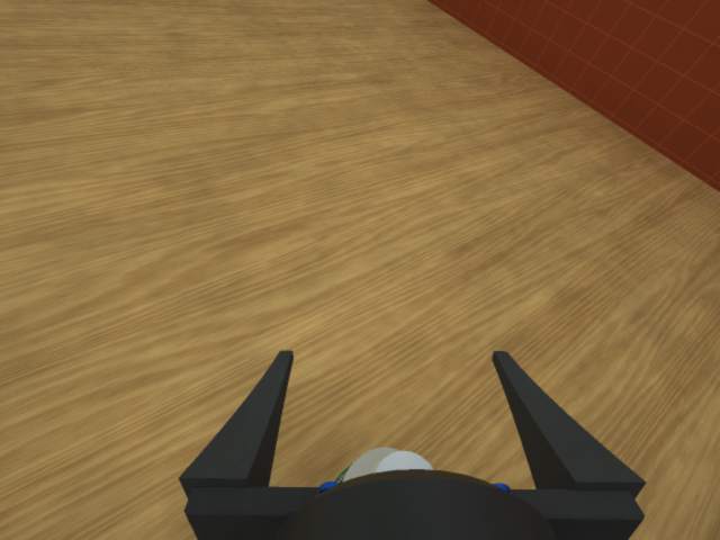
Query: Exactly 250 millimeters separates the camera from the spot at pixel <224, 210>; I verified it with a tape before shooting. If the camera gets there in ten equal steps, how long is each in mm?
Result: 25 millimeters
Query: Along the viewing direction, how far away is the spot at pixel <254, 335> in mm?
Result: about 199 millimeters
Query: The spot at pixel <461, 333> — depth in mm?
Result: about 231 millimeters
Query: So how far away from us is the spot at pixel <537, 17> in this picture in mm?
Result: about 545 millimeters
